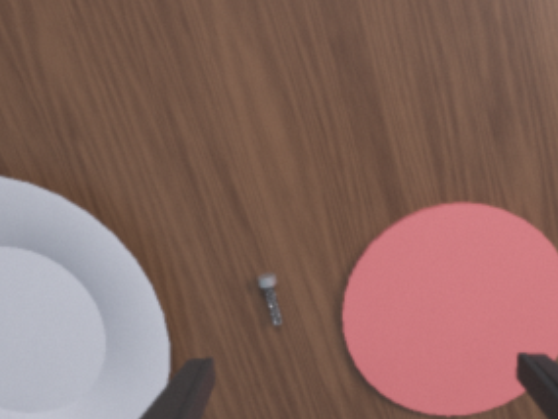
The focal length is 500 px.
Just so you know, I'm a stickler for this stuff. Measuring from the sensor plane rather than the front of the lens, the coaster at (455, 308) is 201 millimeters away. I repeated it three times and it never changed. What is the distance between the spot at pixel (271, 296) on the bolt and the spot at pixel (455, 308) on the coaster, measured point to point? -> ~77 millimeters
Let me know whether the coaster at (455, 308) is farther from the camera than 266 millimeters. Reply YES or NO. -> NO
